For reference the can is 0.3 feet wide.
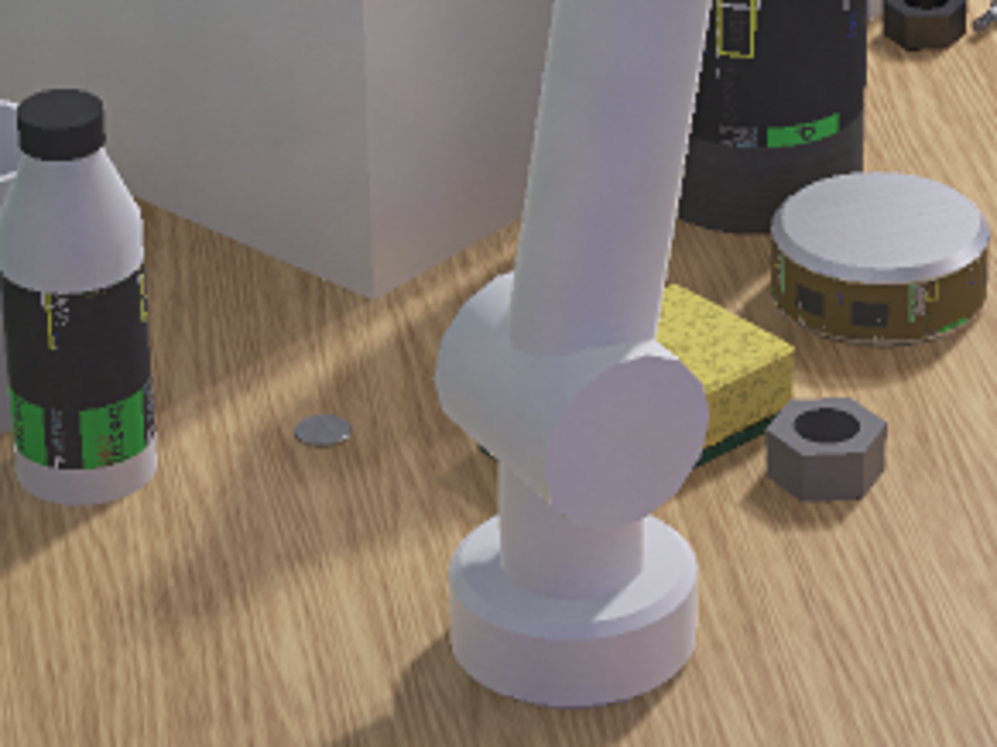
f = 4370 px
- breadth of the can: 0.3 feet
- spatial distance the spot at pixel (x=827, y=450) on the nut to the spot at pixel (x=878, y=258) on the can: 0.4 feet
